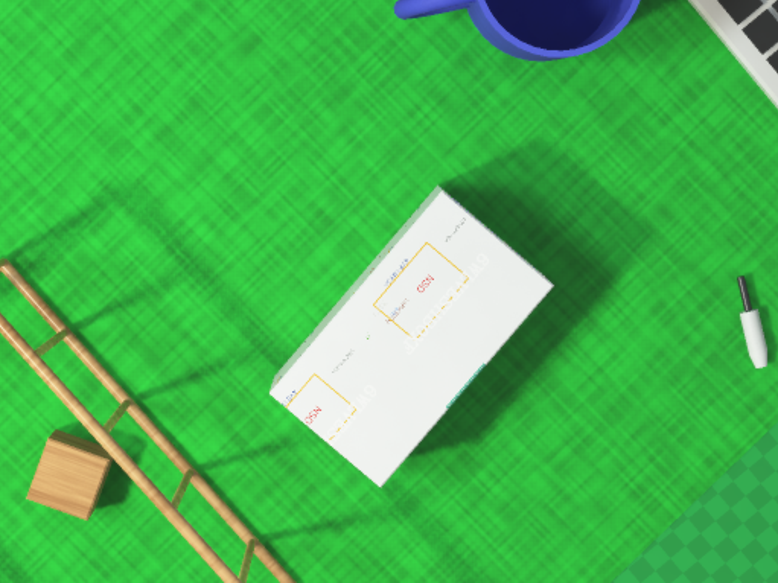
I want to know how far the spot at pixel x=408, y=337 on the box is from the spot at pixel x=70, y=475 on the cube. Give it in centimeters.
Somewhere around 18.5 cm.

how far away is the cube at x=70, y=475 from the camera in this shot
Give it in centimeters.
116.7 cm.

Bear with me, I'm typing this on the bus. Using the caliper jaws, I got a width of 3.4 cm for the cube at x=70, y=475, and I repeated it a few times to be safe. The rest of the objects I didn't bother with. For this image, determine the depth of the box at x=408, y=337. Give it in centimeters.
The depth is 113.7 cm.

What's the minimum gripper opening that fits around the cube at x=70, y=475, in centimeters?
3.4 cm wide.

